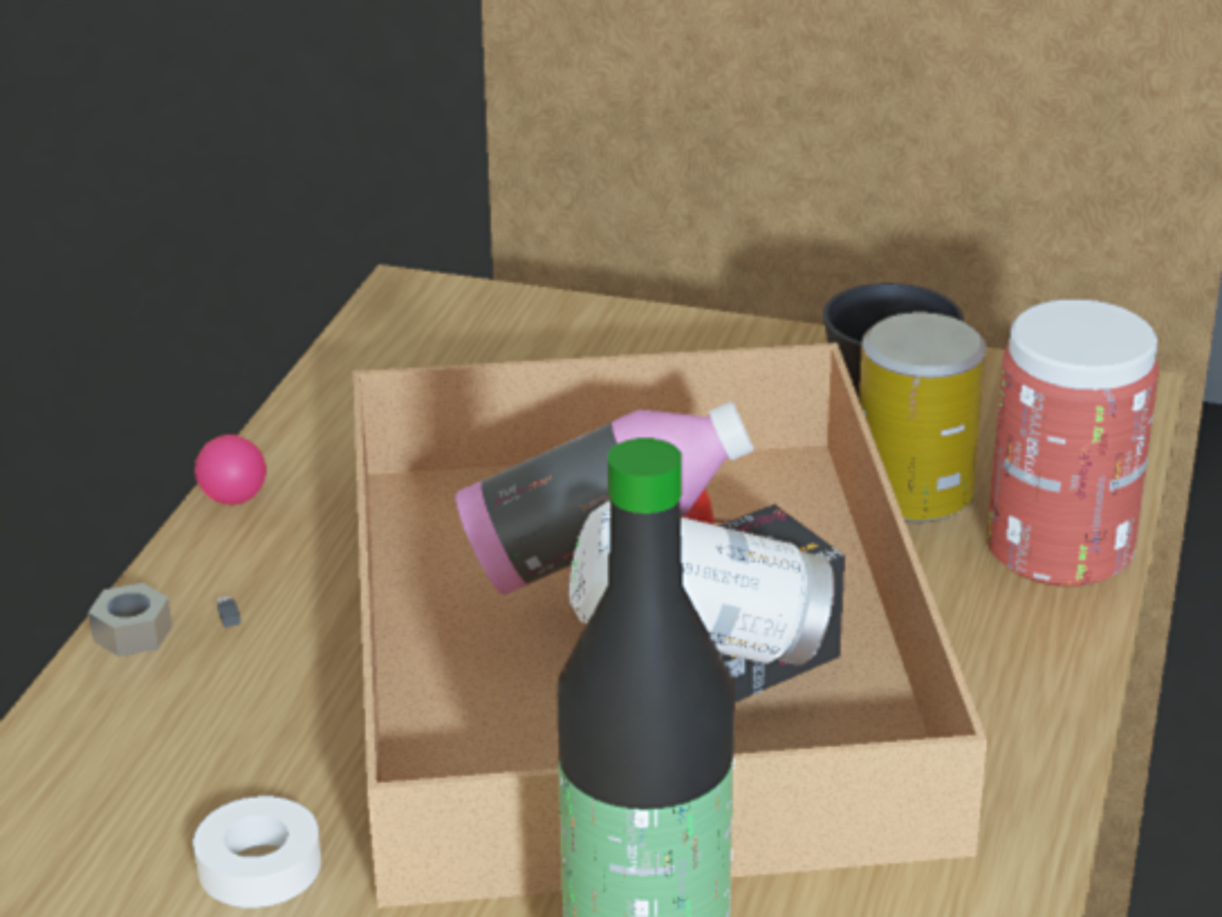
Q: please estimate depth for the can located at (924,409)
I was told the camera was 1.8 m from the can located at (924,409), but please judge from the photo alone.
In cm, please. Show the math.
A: True span ≈ 12.5 cm
Edges: (914, 521), (926, 315)
Span in the image = √((926 − 914)² + (521 − 315)²) = 206 px
Focal length ≈ 2390 px
Distance from the camera = focal length × true span / span in the image = 2390 × 12.5 / 206 = 145.0 cm
